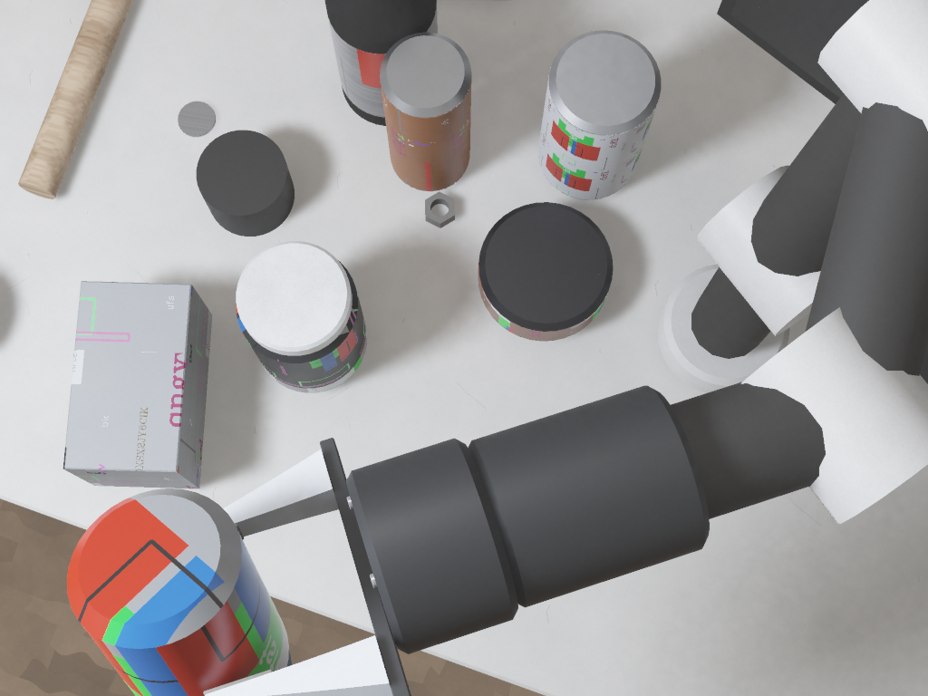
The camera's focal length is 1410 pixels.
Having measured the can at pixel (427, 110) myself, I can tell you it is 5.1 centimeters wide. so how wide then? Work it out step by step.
Physical size = 5.1 cm, as given
Answer: 5.1 cm
